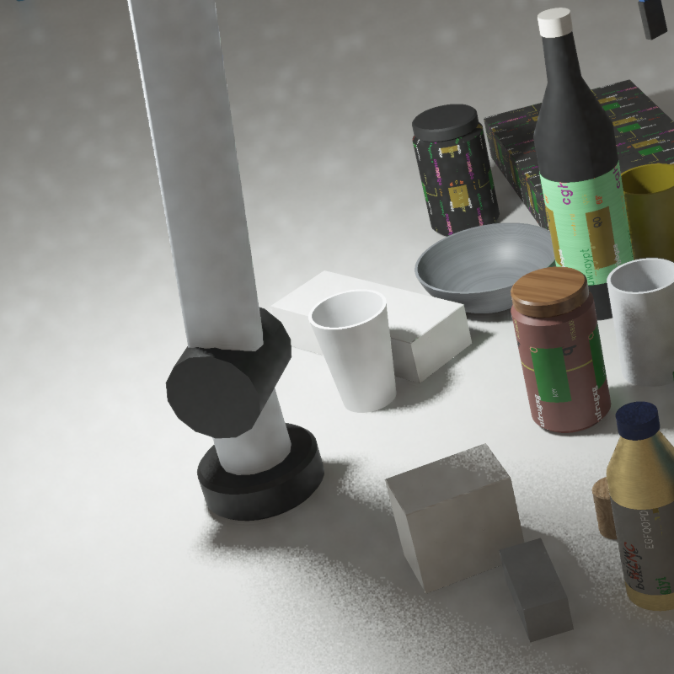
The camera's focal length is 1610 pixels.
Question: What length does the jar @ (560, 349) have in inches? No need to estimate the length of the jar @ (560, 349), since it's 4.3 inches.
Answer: 4.3 inches

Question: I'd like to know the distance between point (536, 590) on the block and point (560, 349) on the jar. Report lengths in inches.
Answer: 7.5 inches

